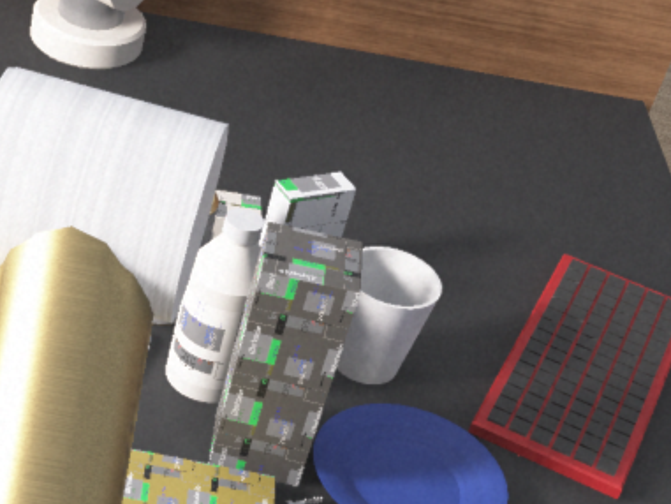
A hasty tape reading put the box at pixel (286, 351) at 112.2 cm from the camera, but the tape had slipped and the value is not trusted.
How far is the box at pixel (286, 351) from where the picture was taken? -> 115 cm
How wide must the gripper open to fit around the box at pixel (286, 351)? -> 7.5 cm
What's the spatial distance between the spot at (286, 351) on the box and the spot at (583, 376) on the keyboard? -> 36.5 cm
